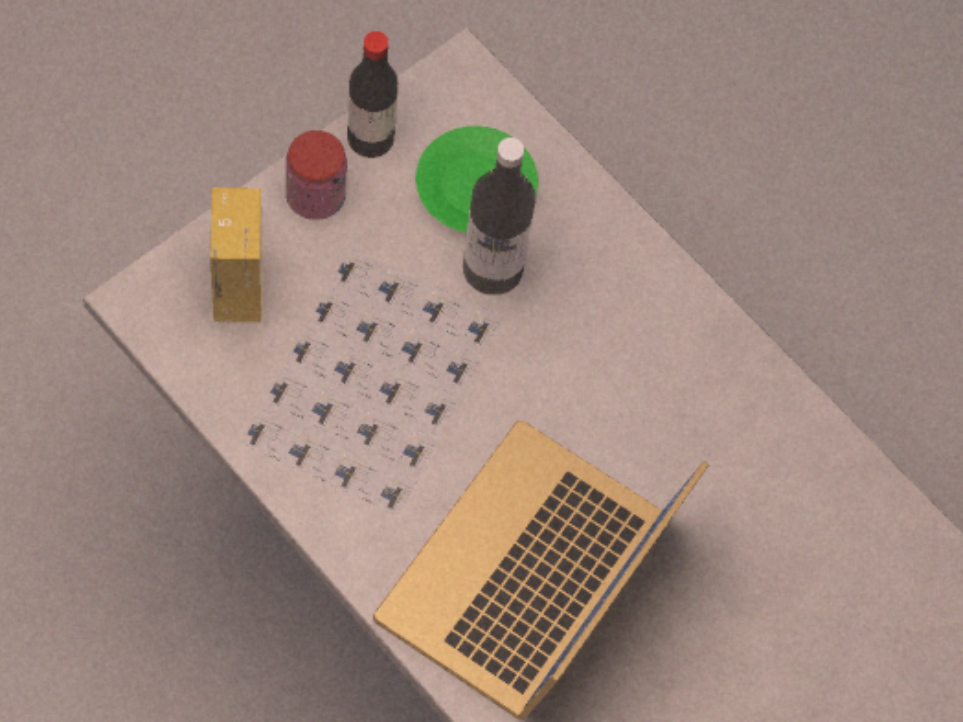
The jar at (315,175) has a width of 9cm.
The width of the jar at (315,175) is 9cm.
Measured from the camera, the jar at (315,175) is 392cm away.
